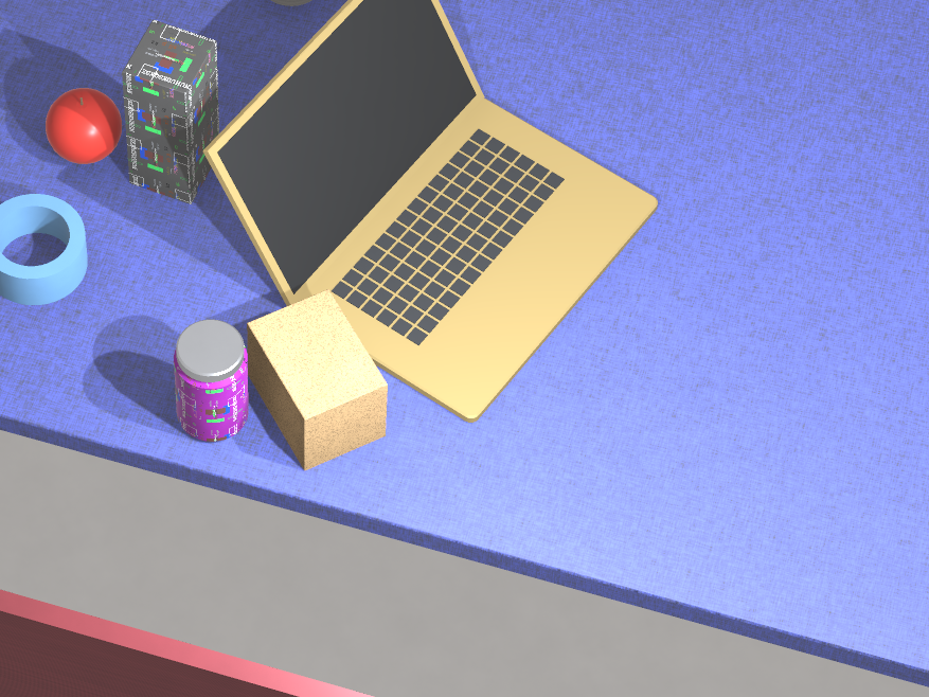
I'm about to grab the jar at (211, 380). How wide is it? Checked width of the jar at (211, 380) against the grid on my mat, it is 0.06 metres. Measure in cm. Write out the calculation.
Real size = 6.0 cm, as given
No estimate is needed, so the answer is 6.0 cm.
